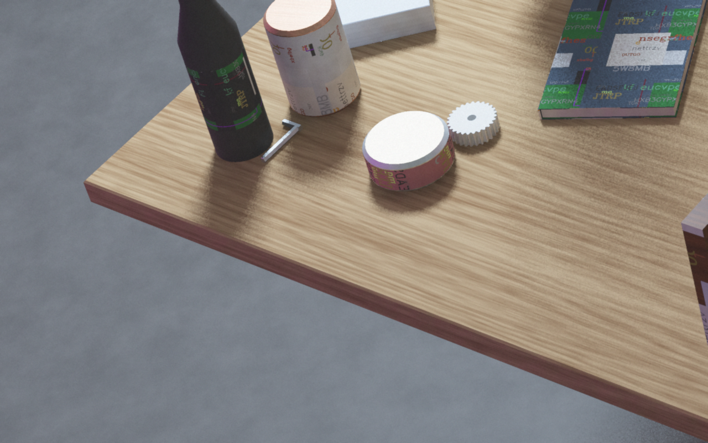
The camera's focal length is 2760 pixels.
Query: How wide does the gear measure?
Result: I'd put it at 0.05 m.
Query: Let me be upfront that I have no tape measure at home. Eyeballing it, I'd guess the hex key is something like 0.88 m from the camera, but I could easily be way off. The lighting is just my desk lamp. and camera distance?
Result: Somewhere near 2.72 m.
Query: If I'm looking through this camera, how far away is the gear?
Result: The depth is 2.65 m.
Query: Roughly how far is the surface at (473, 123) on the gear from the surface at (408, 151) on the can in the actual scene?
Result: 0.08 m or so.
